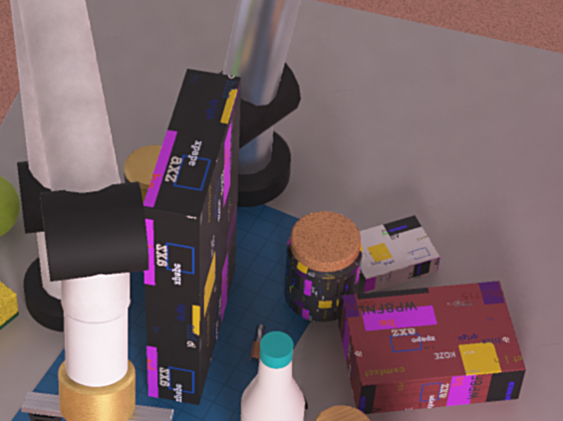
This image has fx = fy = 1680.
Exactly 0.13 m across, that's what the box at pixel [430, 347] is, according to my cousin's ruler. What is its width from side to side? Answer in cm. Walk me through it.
True span = 13.0 cm (as stated)
So the width is 13.0 cm.
